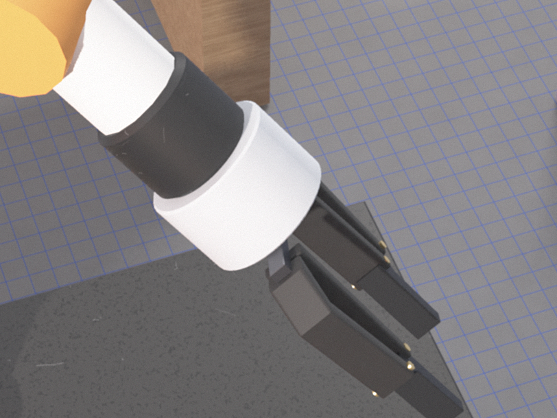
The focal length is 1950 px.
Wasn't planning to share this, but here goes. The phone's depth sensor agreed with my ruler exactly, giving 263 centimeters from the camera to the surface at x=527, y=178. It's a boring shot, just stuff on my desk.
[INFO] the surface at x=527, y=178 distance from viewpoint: 263 centimeters.
